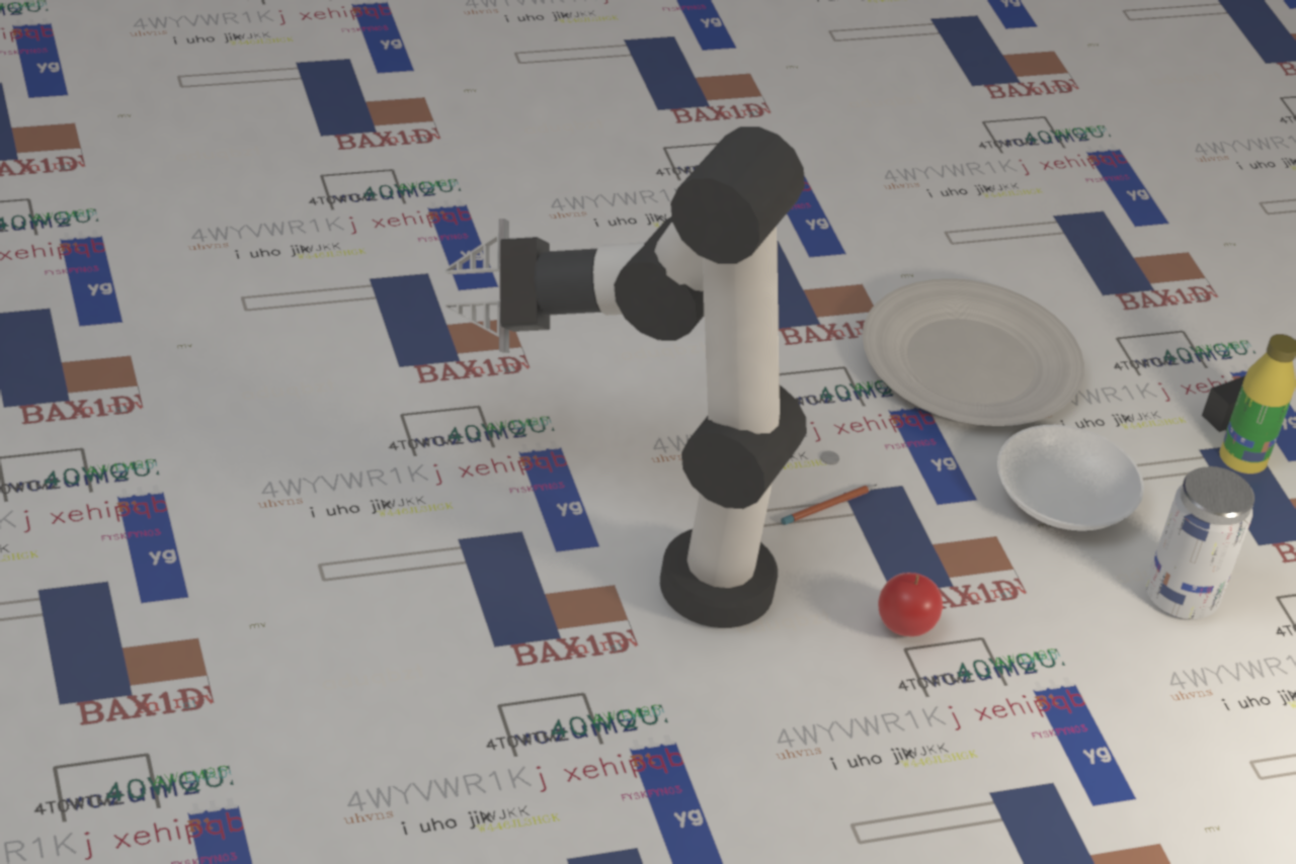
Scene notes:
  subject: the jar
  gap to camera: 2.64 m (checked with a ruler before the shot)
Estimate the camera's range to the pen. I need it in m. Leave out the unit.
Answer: 2.76
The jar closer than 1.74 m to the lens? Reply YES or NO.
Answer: NO
